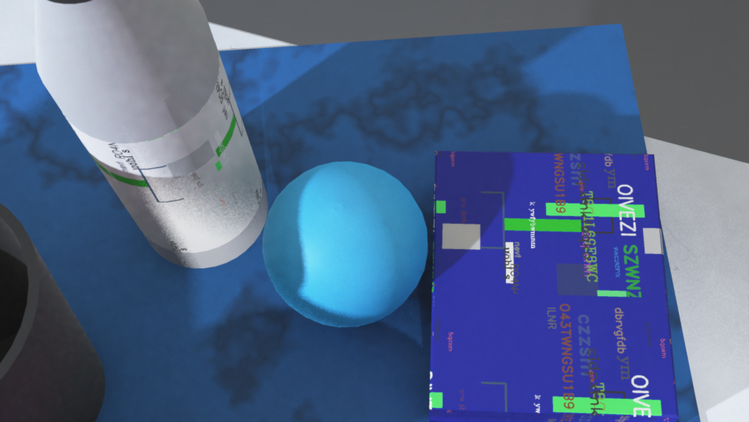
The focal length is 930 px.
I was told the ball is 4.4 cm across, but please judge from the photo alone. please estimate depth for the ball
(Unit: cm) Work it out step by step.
True size ≈ 5.4 cm
Opposite edges: (262, 244), (427, 244)
Size in the image = 427 − 262 = 165 px
Distance = focal length × true size ÷ size in the image = 930 × 5.4 ÷ 165 = 30.4 cm
